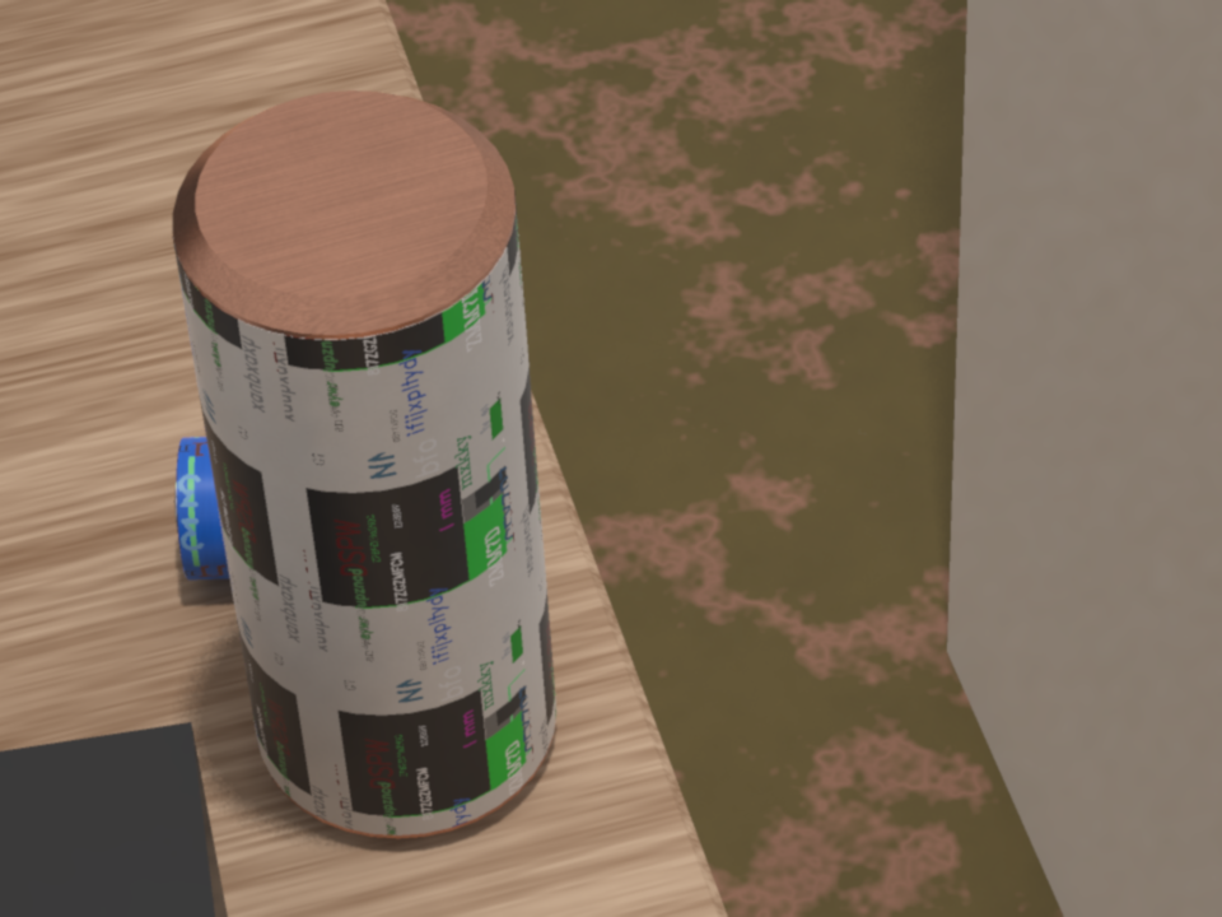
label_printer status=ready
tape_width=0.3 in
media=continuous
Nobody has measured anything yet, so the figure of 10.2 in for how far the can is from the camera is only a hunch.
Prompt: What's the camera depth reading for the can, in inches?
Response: It's roughly 25.3 in from the lens.

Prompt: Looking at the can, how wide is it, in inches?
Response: I'd say 2 in.

